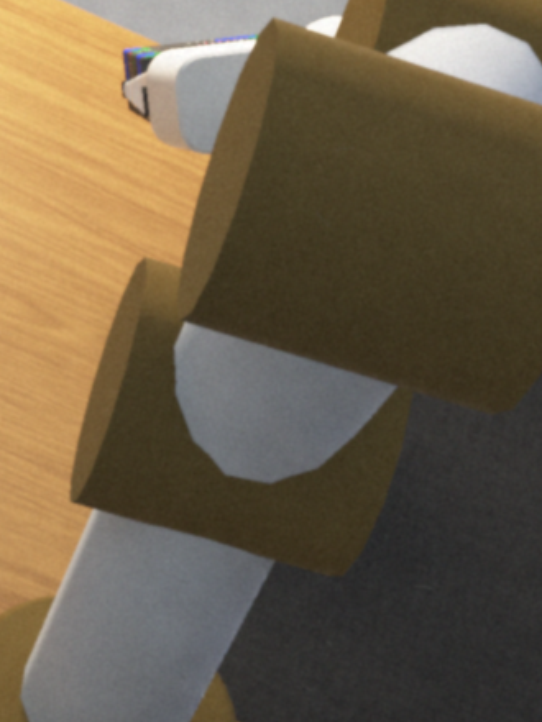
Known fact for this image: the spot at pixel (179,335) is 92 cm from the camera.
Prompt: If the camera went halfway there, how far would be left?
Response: Going by the figure you gave, it's 46 cm.

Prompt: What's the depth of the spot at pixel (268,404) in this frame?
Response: The depth is 86.2 cm.

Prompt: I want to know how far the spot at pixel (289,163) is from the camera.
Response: It's 74.5 cm away.

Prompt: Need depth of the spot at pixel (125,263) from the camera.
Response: It's 141.6 cm away.

